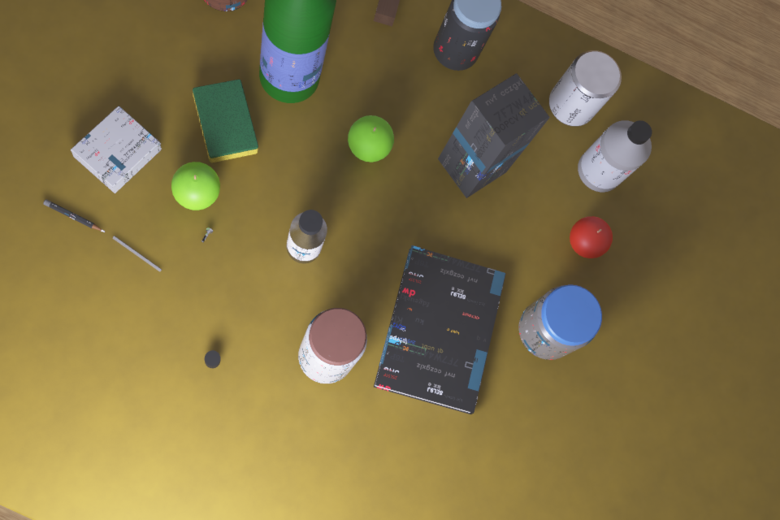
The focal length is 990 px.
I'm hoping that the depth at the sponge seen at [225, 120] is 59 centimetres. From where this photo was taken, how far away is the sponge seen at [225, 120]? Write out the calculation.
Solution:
True size: about 7.0 cm
Endpoints: (200, 126), (249, 114)
Apparent size = sqrt((249 - 200)^2 + (126 - 114)^2) = 50 px
Depth = focal length * true size / apparent size = 990 * 7.0 / 50 = 138.6 cm
